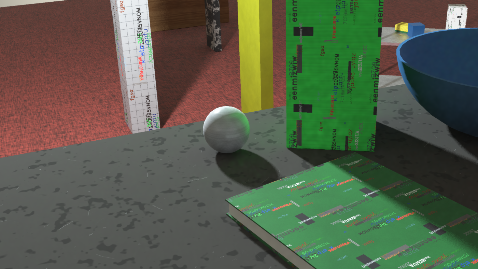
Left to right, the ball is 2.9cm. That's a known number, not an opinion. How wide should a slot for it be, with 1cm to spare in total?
It works out to 3.9cm.
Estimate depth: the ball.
The ball has a depth from the camera of 37.2cm.
